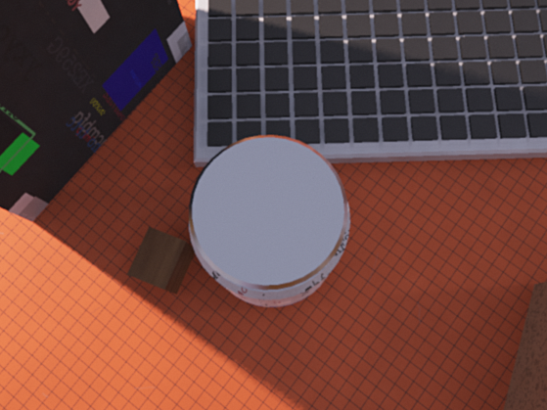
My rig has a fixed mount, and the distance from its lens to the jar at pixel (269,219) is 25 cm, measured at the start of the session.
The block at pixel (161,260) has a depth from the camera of 31 cm.
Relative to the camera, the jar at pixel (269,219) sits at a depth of 25 cm.
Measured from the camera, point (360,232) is 35 cm away.
